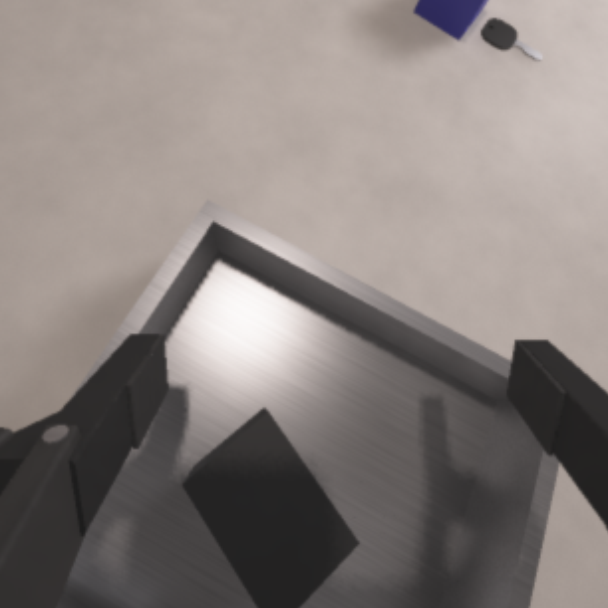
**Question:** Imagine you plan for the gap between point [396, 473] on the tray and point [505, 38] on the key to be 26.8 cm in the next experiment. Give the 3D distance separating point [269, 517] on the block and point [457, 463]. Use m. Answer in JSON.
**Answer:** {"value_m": 0.102}

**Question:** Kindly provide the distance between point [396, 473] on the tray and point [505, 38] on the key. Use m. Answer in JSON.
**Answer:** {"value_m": 0.302}

